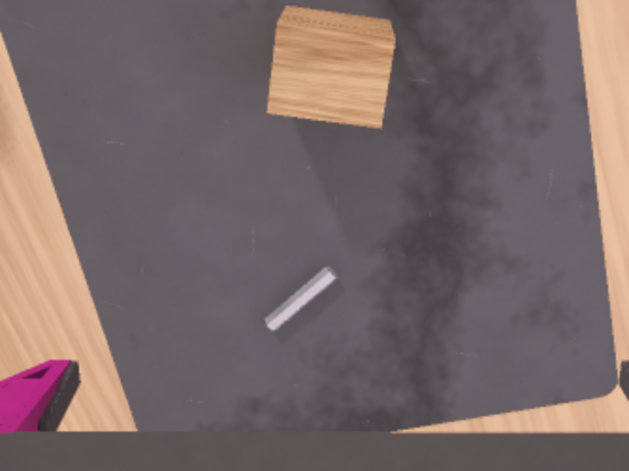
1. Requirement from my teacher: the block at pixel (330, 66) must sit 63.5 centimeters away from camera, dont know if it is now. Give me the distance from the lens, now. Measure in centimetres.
38.1 centimeters.
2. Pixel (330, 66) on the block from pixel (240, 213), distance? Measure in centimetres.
12.1 centimeters.
